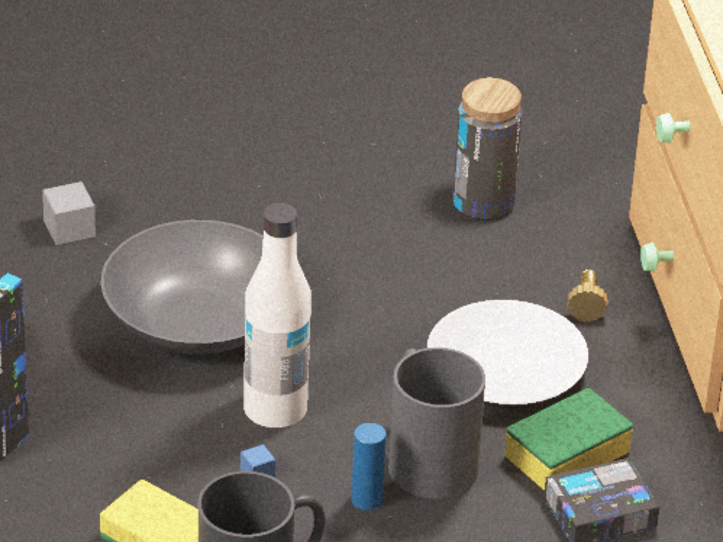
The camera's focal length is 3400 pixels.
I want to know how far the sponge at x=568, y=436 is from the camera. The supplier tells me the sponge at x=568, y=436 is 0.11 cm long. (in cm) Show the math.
0.11 cm can't be right, so I'll go by the picture.
Real size ≈ 10.9 cm
Edge pixels: (515, 465), (620, 414)
Apparent size = √((620 - 515)² + (465 - 414)²) = 117 px
Distance = focal length · real size / apparent size = 3400 · 10.9 / 117 = 316.8 cm
